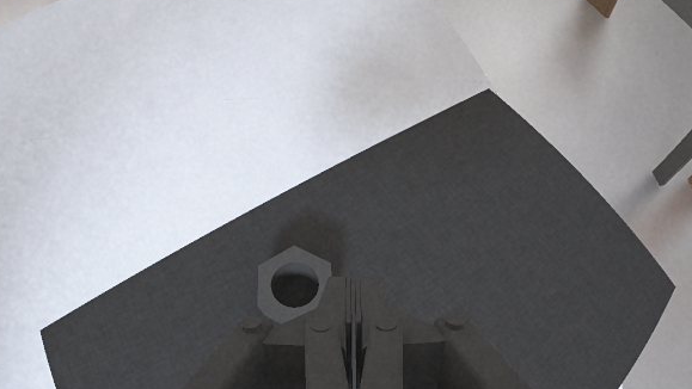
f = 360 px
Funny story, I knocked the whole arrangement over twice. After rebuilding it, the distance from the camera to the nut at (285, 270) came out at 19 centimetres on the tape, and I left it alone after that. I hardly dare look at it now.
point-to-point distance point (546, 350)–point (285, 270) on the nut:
16.2 centimetres
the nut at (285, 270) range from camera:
19 centimetres
